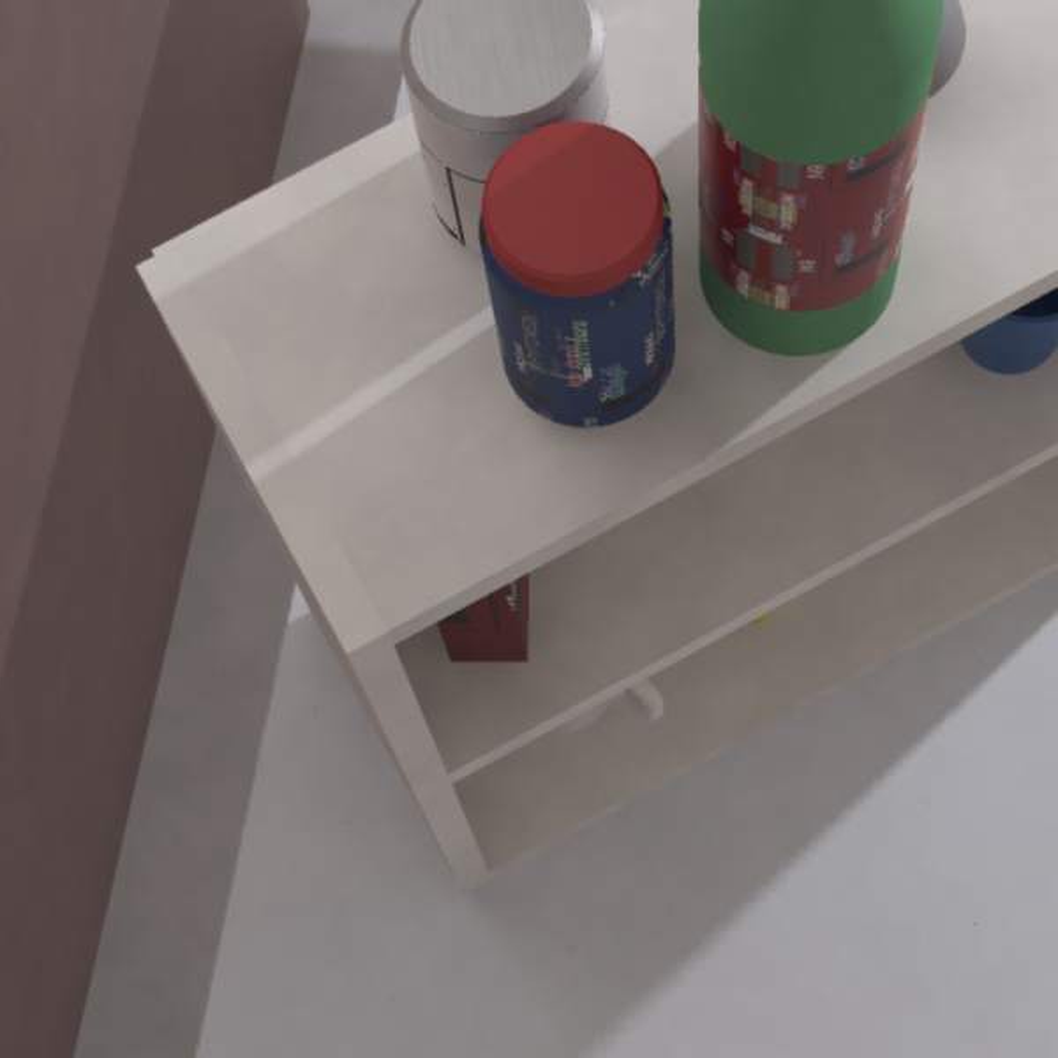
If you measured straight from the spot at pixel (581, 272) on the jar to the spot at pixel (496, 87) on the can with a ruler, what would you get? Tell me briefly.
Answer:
3.6 inches
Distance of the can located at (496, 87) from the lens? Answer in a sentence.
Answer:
I'd estimate 32.3 inches.
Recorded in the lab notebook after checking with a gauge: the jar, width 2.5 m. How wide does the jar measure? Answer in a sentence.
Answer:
About 2.5 inches, going by the photo. Is 2.5 m a typo?
